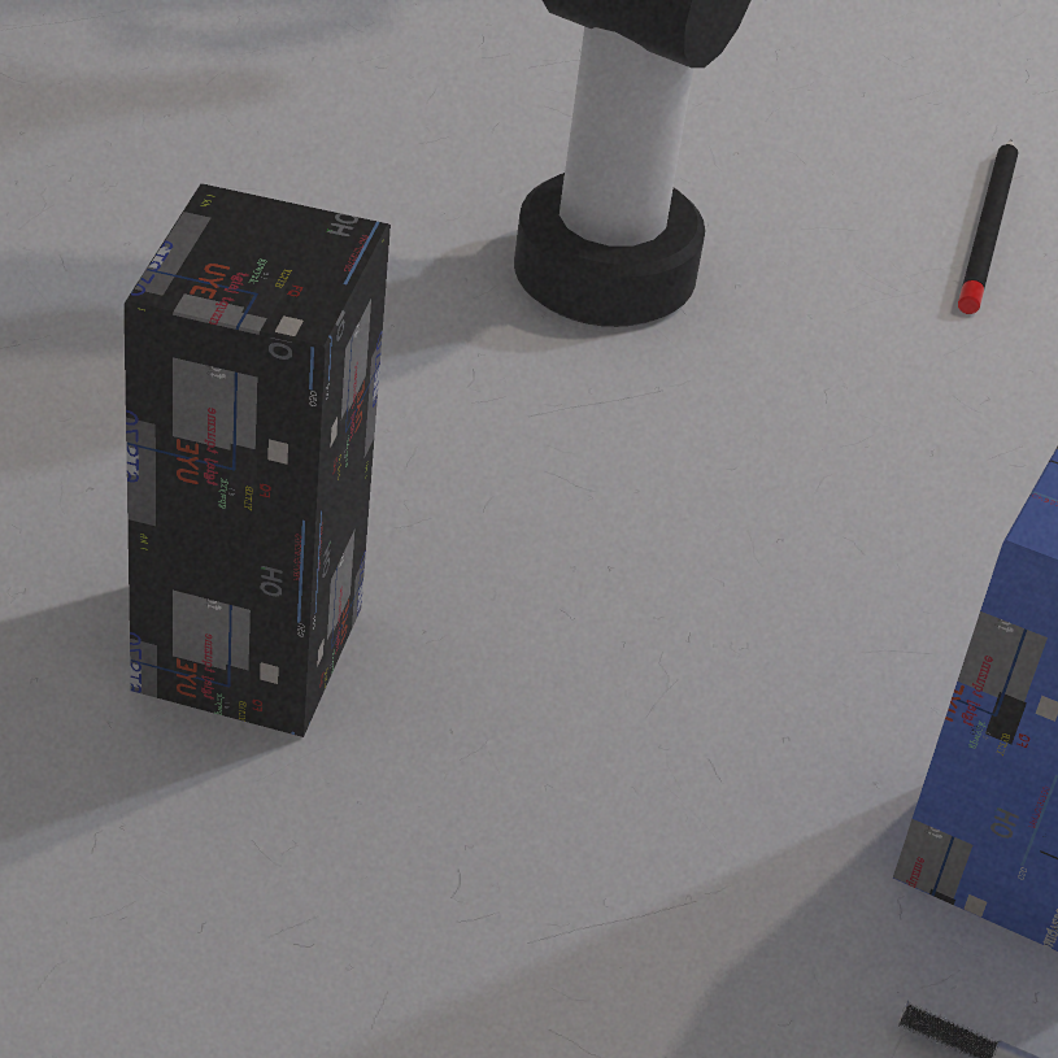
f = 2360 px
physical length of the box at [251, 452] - 0.198 meters.
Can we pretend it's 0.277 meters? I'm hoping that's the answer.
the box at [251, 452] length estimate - 0.198 meters.
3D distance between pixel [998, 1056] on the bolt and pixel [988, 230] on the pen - 0.48 meters.
